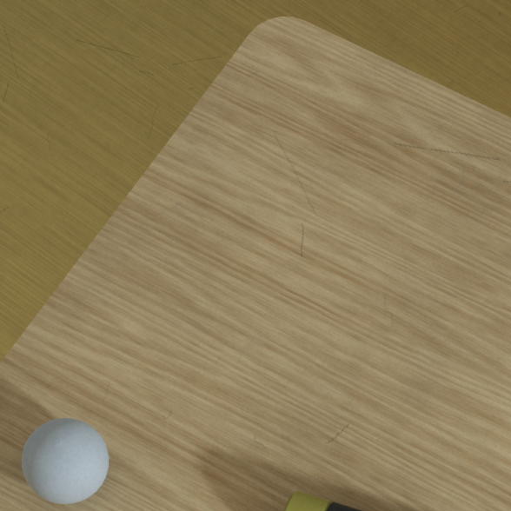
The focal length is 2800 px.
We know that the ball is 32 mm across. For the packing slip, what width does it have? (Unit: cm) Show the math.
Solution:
Actual size ~ 3.2 cm (from the question)
No estimate is needed, so the answer is 3.2 cm.
